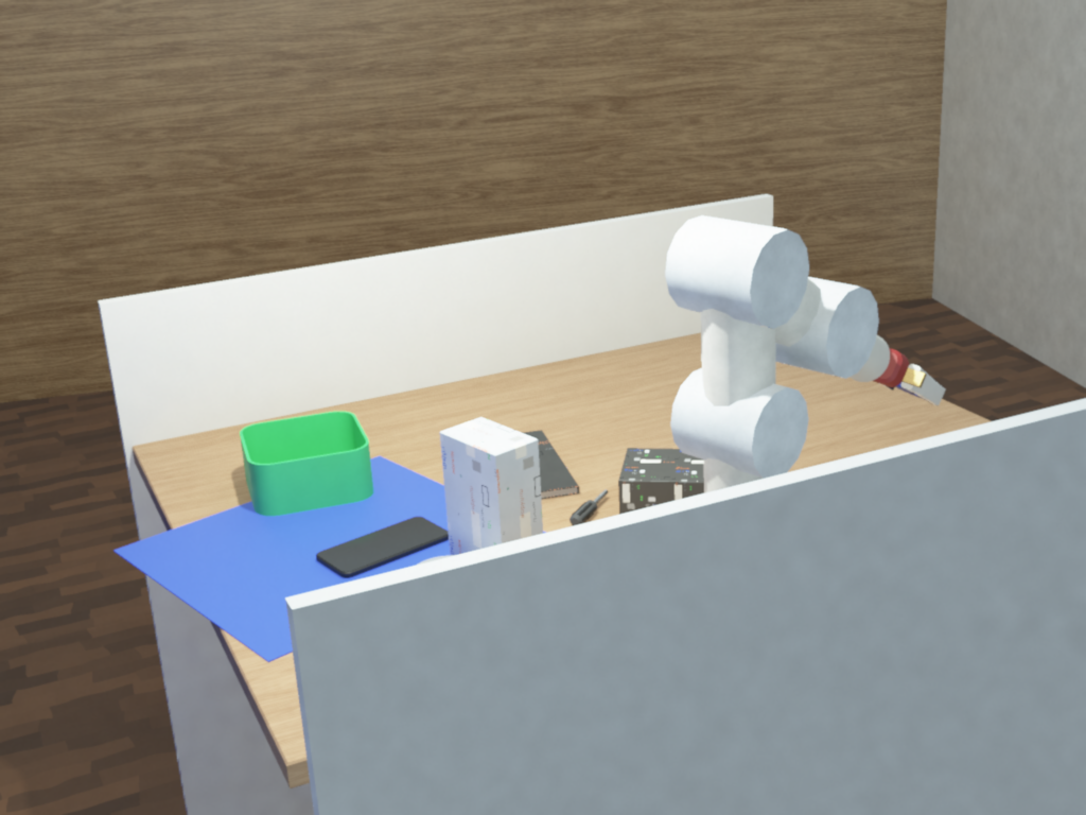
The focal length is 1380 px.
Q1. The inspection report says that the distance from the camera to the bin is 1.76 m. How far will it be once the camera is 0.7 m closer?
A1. Going by the figure you gave, it's 1.06 m.

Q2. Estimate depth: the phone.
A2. 1.65 m.

